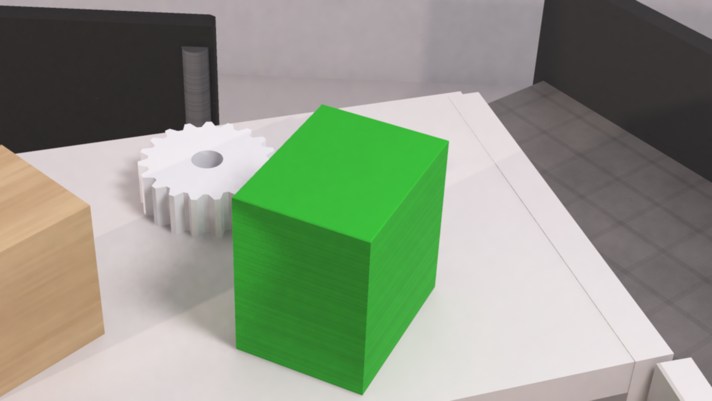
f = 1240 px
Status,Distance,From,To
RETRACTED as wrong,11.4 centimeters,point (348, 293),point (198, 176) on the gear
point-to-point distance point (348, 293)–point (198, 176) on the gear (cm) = 11.7
